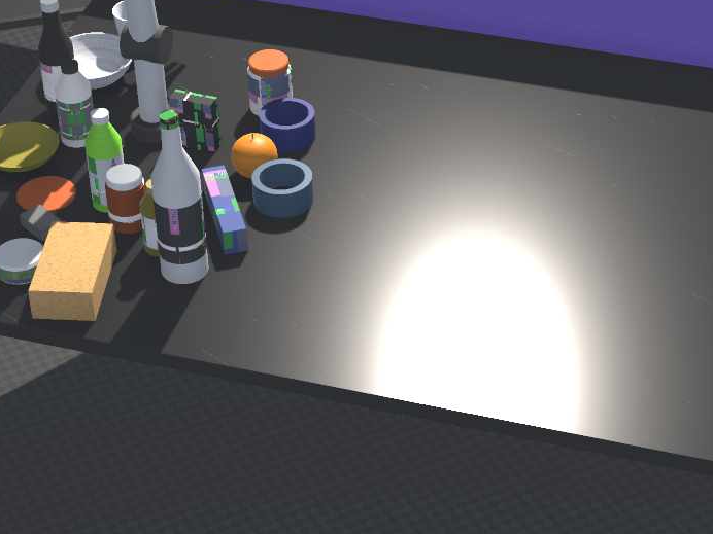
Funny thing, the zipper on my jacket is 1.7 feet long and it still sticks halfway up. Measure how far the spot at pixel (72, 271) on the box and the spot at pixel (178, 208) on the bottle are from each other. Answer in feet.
0.7
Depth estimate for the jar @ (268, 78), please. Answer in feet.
12.9
